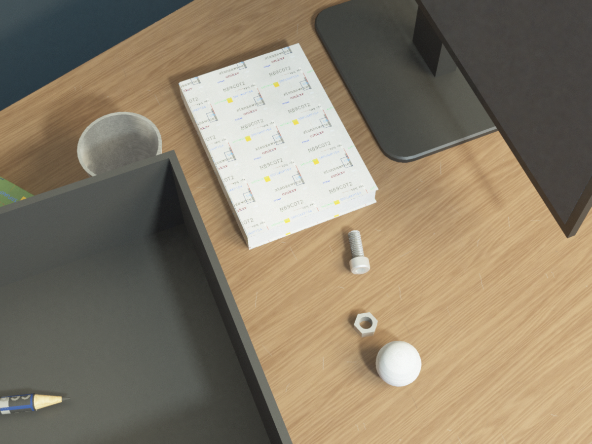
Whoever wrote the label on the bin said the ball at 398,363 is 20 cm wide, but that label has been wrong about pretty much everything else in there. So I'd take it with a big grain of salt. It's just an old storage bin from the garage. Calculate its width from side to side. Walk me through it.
Distance ~ 76.4 cm
Edges: (378, 373), (418, 353)
Size in pixels = sqrt((418 - 378)**2 + (373 - 353)**2) = 45 px
Focal length ~ 880 px
Physical size = distance * size in pixels / focal length = 76.4 * 45 / 880 = 3.9 cm
